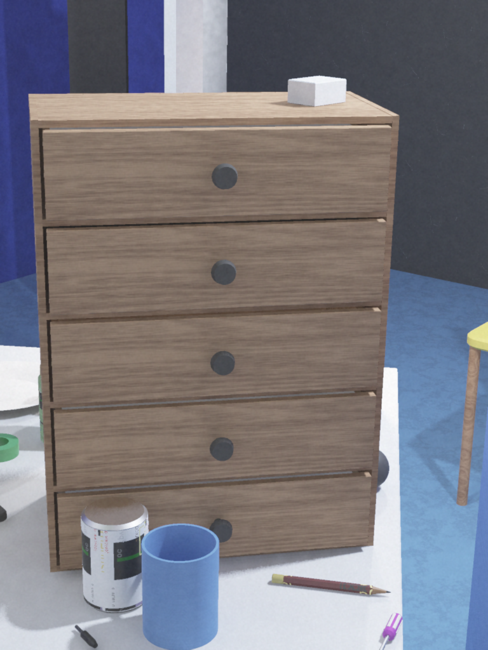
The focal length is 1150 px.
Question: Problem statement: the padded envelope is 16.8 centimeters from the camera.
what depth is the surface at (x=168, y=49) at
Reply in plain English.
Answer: 327.1 centimeters from the camera.

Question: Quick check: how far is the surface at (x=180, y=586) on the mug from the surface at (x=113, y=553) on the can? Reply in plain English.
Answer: About 9.9 centimeters.

